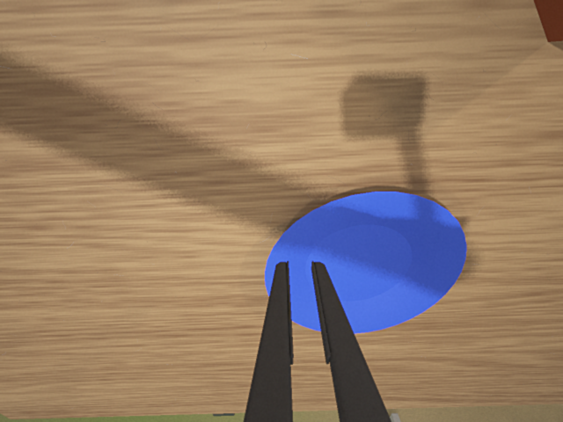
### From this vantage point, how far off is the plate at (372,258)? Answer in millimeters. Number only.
230

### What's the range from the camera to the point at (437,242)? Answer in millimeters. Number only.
209

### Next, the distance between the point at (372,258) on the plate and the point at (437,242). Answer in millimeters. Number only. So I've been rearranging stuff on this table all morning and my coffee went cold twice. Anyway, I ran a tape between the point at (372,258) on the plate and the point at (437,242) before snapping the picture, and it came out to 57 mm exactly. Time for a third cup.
57

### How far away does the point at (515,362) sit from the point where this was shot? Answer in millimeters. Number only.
351

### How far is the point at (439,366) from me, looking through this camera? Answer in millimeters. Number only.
354

